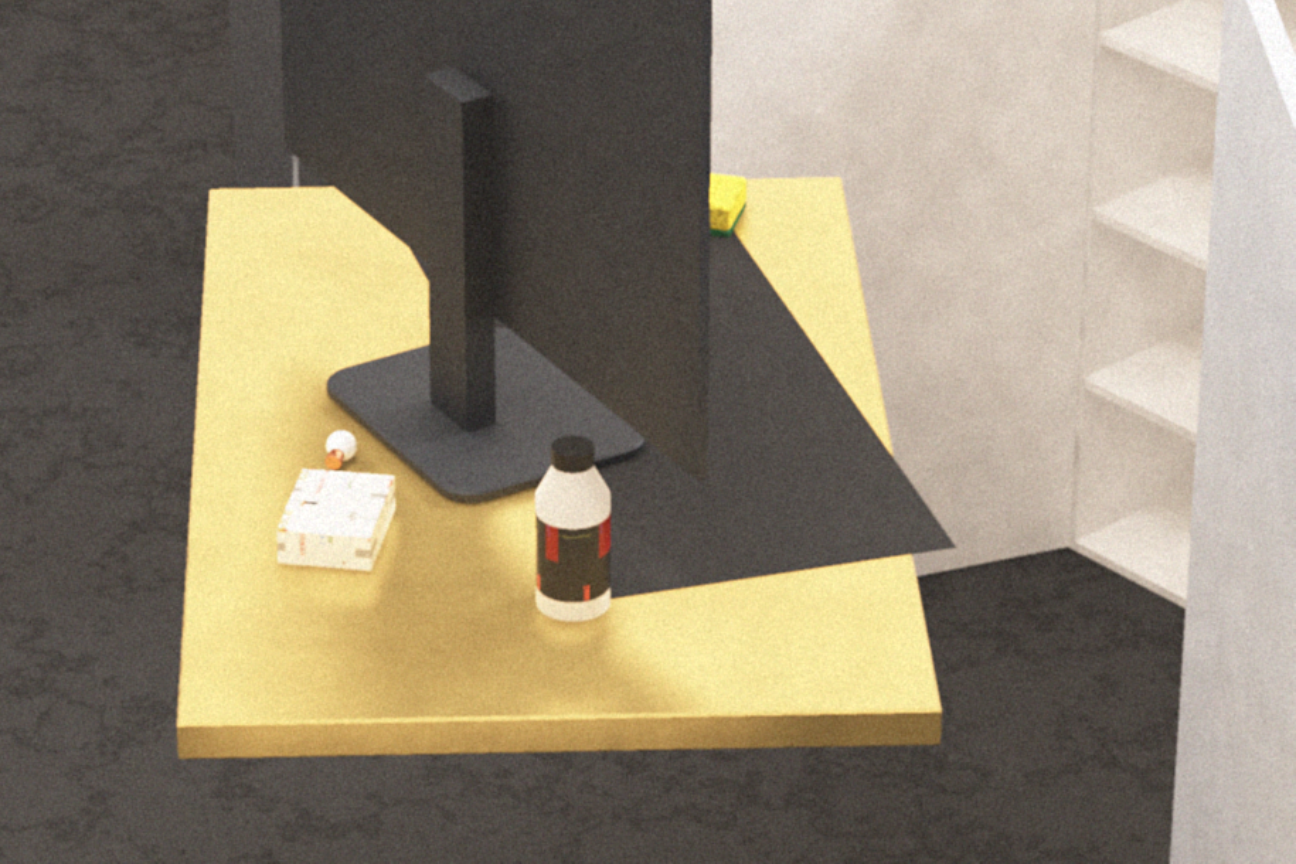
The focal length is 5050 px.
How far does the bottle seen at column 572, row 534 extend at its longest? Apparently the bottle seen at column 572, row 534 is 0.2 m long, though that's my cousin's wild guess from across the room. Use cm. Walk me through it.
Distance from the camera ≈ 348.9 cm
Opposite edges: (572, 436), (572, 621)
Size in pixels = 621 − 436 = 185 px
Physical size = distance from the camera × size in pixels ÷ focal length = 348.9 × 185 ÷ 5050 = 12.8 cm
